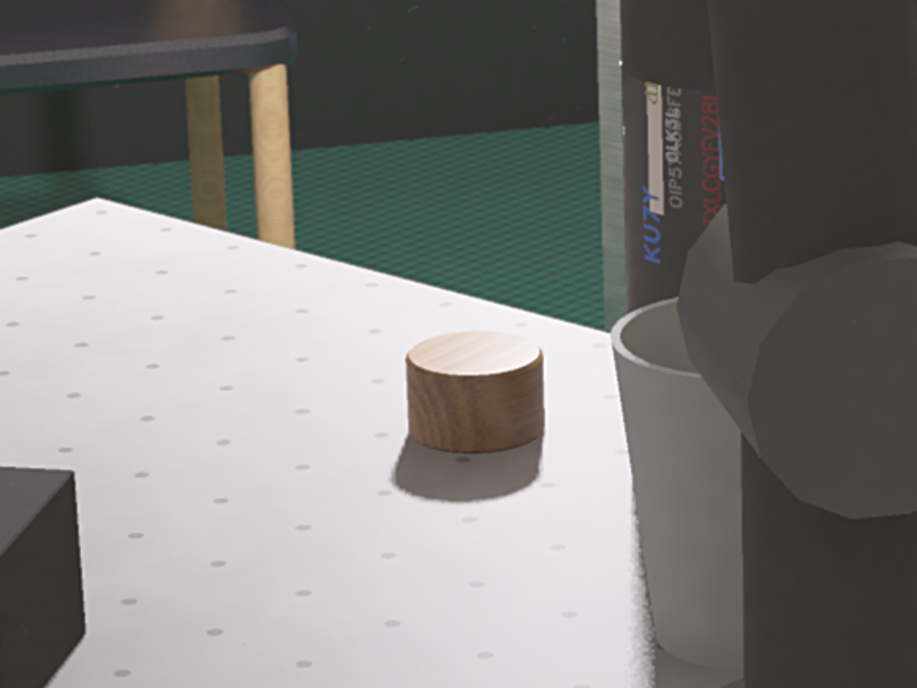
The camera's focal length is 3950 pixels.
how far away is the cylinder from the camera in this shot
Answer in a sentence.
The depth of the cylinder is 1.43 m.

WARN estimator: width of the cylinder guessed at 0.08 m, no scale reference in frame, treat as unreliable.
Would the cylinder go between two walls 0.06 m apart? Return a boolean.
true

